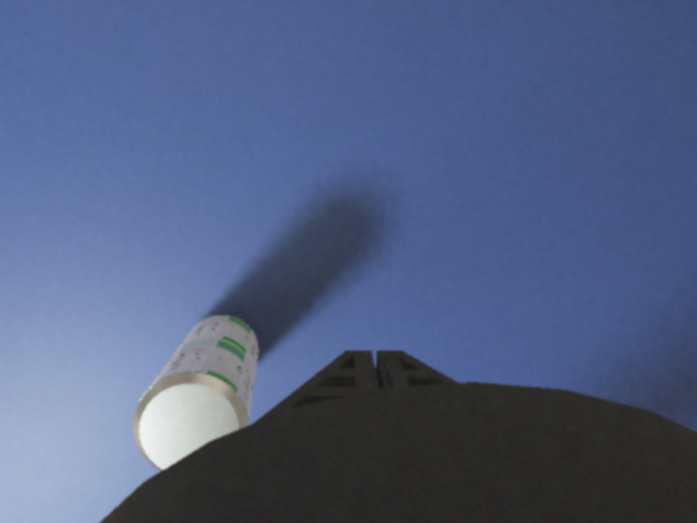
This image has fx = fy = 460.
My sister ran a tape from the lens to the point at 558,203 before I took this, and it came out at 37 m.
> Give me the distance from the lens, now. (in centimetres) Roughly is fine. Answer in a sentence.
I think there's been a mix-up: it looks like 37 cm, not 37 m.
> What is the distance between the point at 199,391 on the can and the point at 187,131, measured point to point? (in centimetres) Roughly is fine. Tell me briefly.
Roughly 19 cm in a straight line.
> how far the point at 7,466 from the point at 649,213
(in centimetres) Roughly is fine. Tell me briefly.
About 53 cm, straight-line.
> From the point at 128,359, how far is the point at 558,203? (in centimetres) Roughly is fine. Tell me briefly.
Looks like 35 cm.
